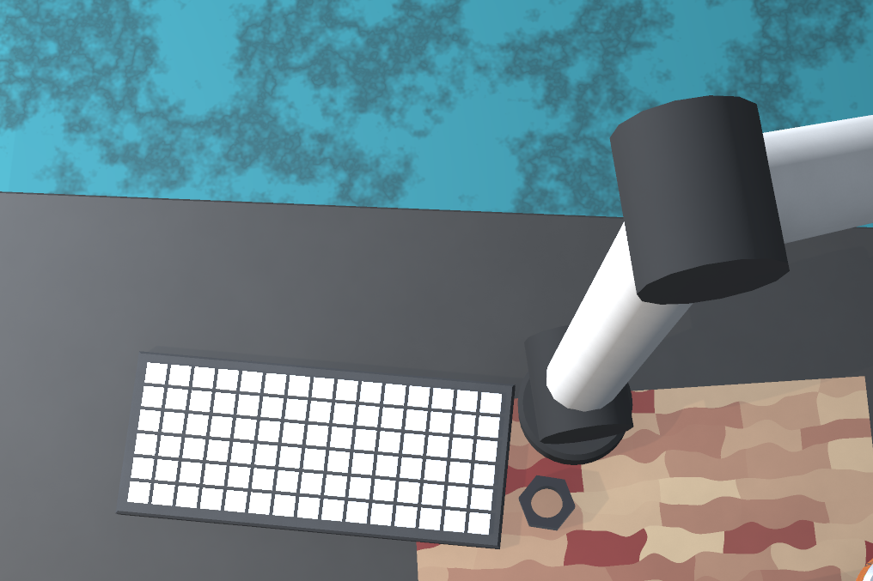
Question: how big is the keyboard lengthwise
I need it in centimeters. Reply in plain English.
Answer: Around 30 centimeters long.

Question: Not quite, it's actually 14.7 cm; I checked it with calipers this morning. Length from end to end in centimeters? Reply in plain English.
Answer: From what you told me, 14.7 centimeters.

